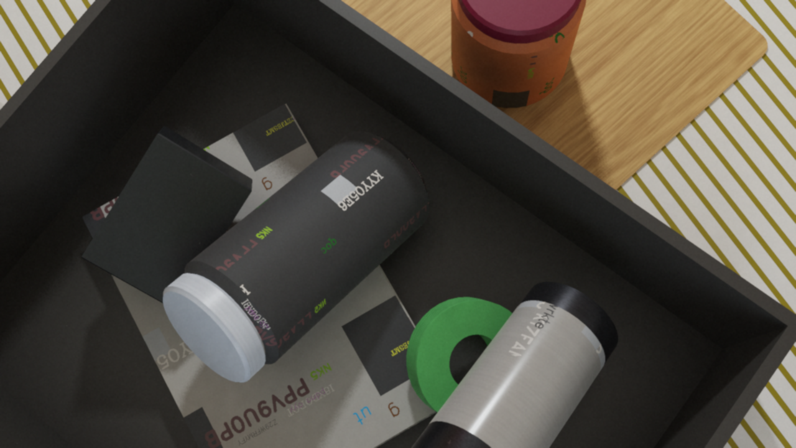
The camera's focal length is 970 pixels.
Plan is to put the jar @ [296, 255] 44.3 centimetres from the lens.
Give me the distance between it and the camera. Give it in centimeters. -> approximately 50.8 centimetres
